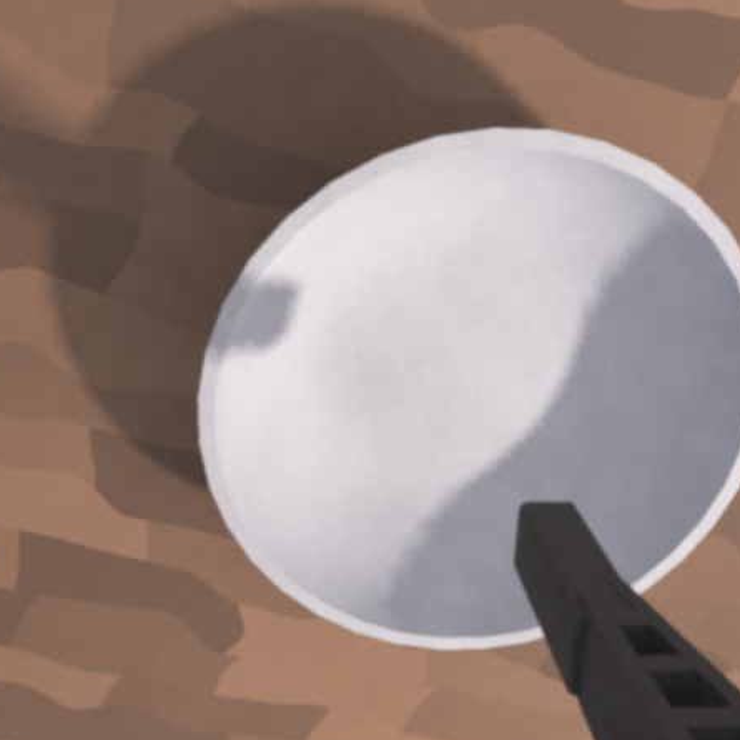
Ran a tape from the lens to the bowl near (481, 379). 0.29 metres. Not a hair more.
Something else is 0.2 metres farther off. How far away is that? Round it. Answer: 0.49 metres
